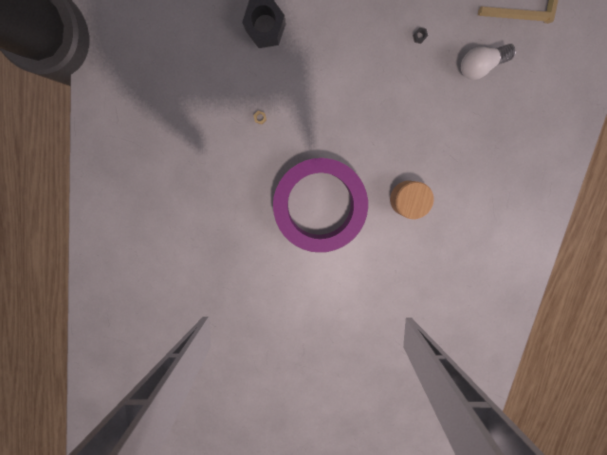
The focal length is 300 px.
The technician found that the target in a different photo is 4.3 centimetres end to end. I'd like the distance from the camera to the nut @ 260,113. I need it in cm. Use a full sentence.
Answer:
The range from the camera to the nut @ 260,113 is 33.6 centimetres.
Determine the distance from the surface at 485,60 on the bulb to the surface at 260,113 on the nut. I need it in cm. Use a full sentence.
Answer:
Between the surface at 485,60 on the bulb and the surface at 260,113 on the nut, the distance is 24 centimetres.
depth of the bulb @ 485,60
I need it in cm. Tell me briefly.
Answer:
The scene depth at the bulb @ 485,60 is 30.5 centimetres.
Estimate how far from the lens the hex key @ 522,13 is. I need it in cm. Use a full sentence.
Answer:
The distance from the camera to the hex key @ 522,13 is 31.7 centimetres.
